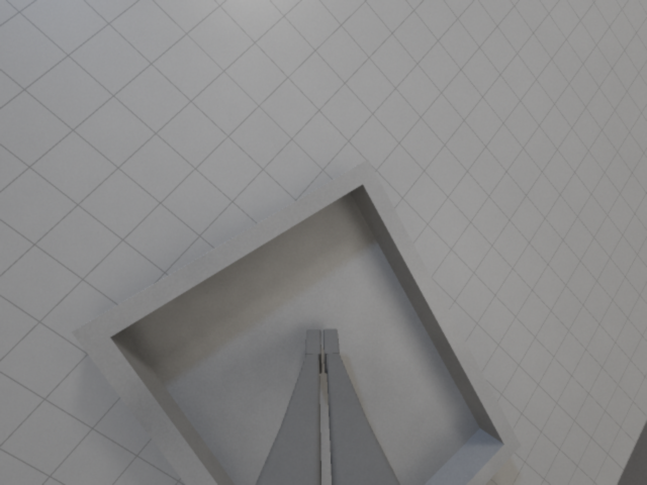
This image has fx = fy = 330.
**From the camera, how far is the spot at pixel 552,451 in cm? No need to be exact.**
19 cm

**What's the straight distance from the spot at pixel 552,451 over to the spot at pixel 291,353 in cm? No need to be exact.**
17 cm

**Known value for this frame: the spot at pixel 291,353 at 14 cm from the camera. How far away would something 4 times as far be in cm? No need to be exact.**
56 cm

